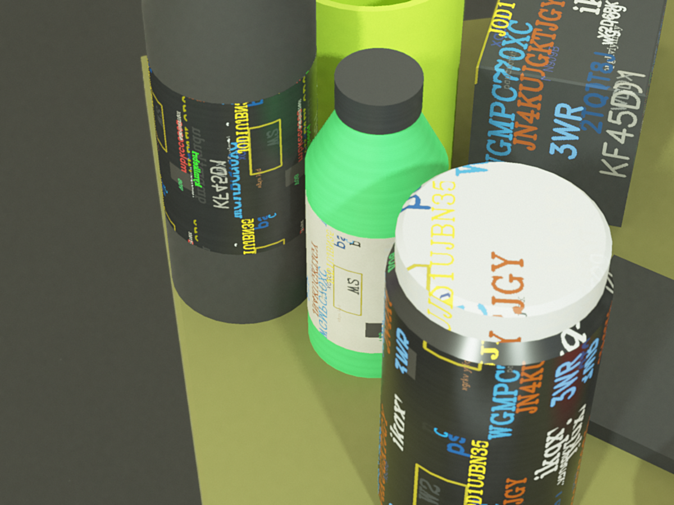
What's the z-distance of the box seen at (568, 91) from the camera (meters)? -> 0.611m
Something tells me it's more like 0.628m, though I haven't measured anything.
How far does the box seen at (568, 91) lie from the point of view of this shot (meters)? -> 0.611m
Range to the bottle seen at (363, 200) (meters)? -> 0.534m
